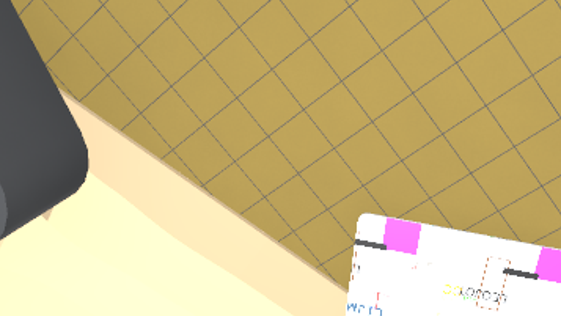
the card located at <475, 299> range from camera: 18.5 cm.
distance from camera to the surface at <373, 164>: 18.3 cm.
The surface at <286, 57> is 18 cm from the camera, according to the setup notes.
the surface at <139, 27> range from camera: 19.2 cm.
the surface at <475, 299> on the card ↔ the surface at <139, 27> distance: 14.3 cm.
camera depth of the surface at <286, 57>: 18 cm.
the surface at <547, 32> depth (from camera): 15.3 cm.
